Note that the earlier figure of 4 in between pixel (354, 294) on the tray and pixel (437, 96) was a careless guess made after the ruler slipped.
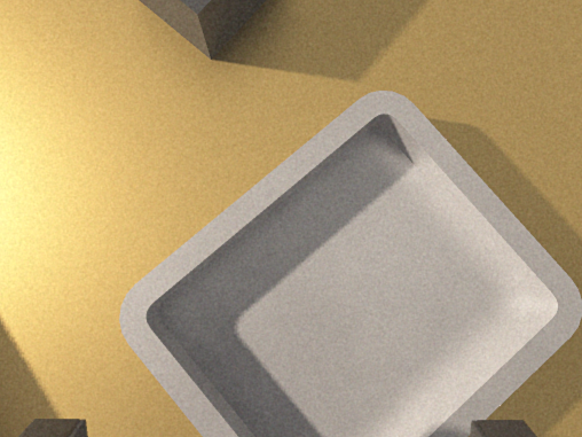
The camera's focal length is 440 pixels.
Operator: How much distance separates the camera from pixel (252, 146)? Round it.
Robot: 6 in.
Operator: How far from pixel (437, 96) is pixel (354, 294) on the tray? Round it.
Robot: 3 in.
